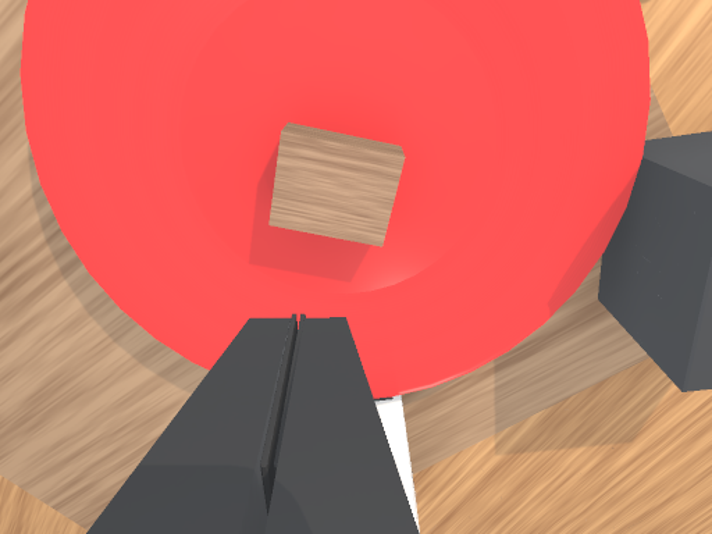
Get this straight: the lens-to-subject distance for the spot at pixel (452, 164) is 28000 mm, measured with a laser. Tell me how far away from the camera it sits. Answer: I think there's been a mix-up: it looks like 192 mm, not 28000 mm.
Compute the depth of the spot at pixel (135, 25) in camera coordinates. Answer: Approximately 163 mm.
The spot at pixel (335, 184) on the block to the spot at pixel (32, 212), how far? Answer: Approximately 140 mm.
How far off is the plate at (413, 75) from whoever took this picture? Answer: Approximately 177 mm.
